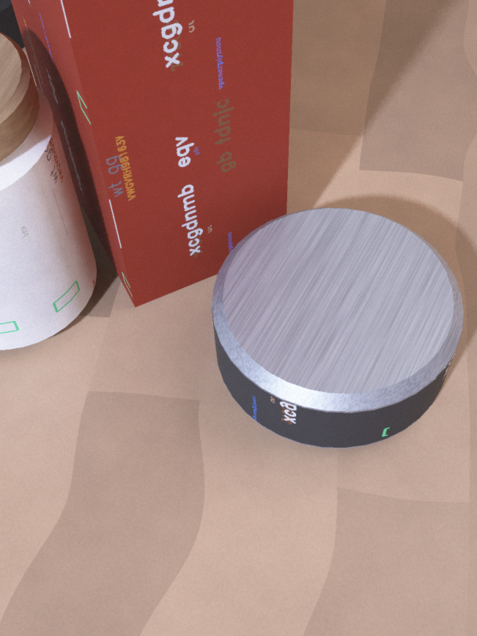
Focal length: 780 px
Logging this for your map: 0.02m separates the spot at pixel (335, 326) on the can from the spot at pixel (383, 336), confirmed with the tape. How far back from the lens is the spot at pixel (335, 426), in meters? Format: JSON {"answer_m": 0.312}
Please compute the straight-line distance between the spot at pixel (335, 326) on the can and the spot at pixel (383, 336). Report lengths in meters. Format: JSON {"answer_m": 0.02}
